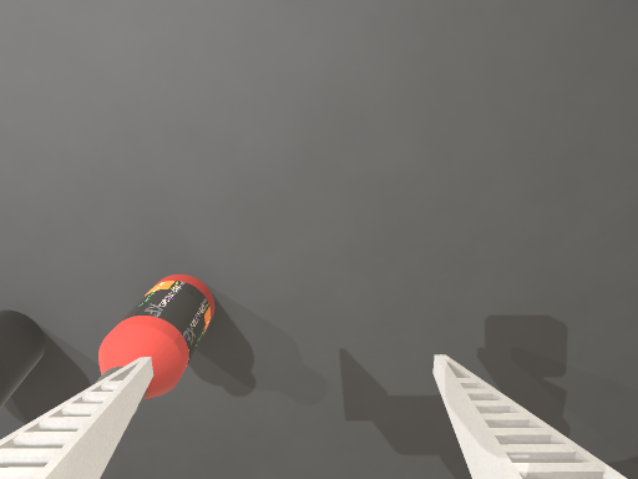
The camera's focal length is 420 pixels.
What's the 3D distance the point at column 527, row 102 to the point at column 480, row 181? about 7 centimetres
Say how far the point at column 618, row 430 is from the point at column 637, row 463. about 4.9 centimetres
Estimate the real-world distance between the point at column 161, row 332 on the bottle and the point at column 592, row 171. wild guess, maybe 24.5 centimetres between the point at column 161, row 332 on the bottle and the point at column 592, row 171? about 36.1 centimetres
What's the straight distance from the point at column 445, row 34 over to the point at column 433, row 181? about 11.2 centimetres
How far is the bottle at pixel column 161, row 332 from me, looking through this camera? about 28.5 centimetres
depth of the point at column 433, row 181 about 35 centimetres
